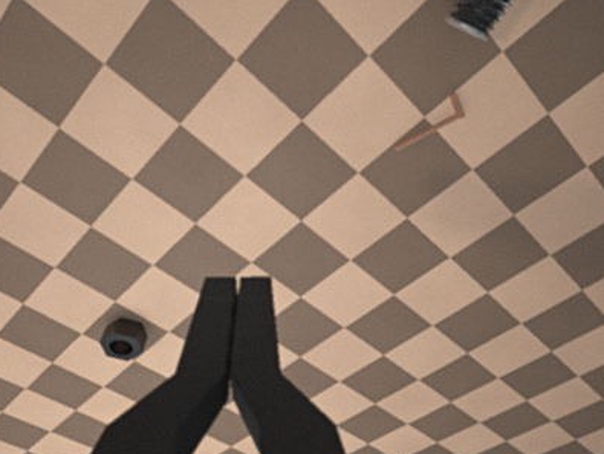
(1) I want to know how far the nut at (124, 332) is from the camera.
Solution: 25.9 centimetres
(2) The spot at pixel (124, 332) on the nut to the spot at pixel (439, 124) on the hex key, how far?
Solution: 23.3 centimetres
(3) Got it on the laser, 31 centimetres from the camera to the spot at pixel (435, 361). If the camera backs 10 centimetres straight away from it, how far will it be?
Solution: 41 centimetres
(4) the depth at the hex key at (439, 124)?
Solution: 19.2 centimetres
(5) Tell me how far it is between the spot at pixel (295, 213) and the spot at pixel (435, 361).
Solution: 17.2 centimetres
